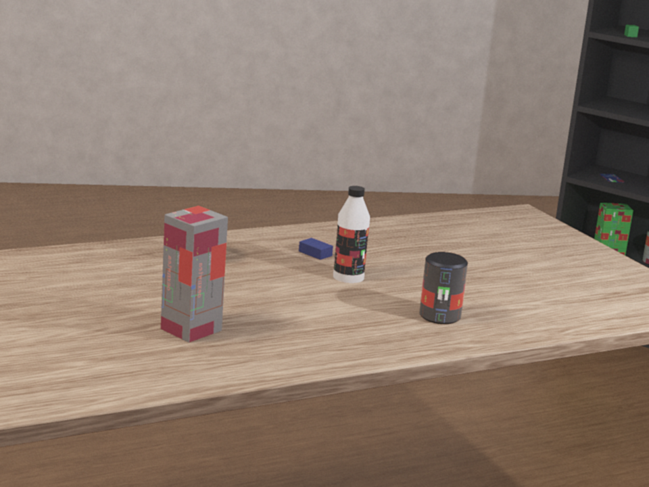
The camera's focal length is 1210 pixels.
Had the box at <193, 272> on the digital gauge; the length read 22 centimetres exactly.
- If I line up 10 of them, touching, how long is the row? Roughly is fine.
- 220 centimetres
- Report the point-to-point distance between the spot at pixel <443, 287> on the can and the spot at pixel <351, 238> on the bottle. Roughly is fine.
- 23 centimetres
